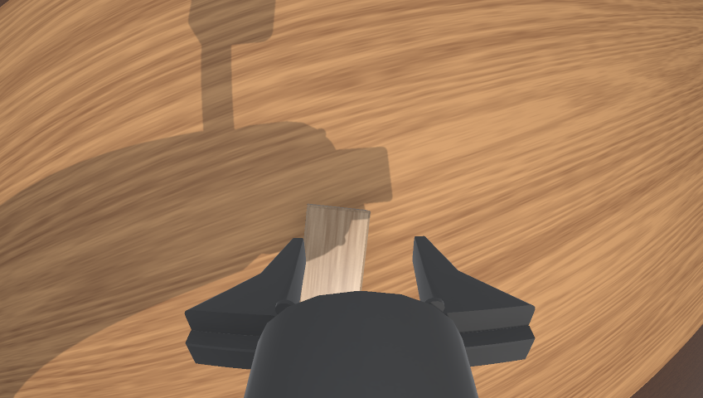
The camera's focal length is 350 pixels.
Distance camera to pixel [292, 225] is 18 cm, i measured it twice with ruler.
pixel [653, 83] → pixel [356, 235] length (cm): 28.7
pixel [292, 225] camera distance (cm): 18
